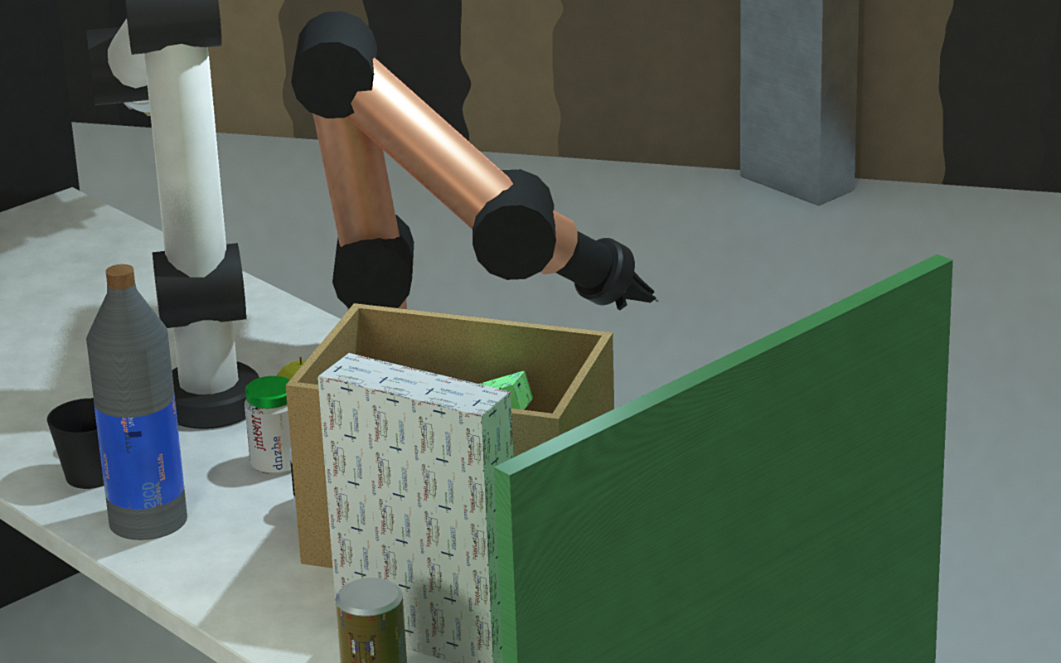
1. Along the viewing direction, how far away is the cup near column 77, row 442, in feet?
about 9.8 ft
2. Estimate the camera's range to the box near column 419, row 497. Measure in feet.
about 8.6 ft
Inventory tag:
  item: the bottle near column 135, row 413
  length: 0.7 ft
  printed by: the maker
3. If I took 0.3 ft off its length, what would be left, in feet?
0.4 ft
